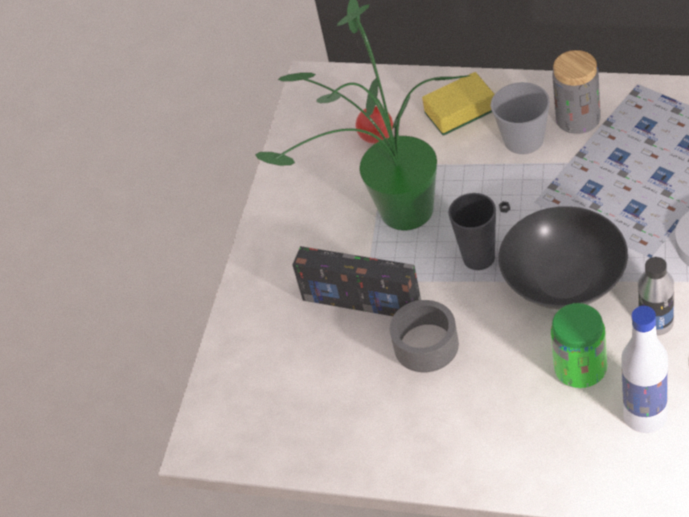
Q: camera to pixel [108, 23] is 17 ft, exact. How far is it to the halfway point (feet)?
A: 8.5
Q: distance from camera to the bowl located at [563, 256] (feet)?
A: 9.5
